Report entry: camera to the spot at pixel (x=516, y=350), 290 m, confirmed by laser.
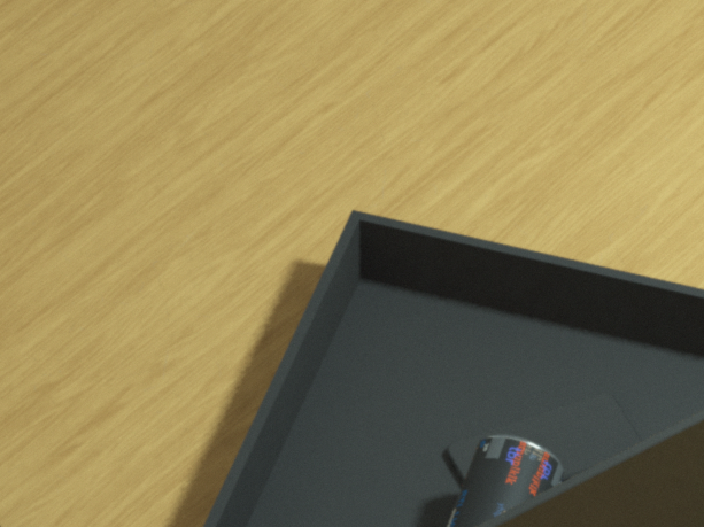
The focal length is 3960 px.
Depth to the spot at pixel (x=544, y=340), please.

3.4 m.

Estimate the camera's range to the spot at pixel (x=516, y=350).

It looks closer to 3.4 m, so I'd double-check that 290 m.

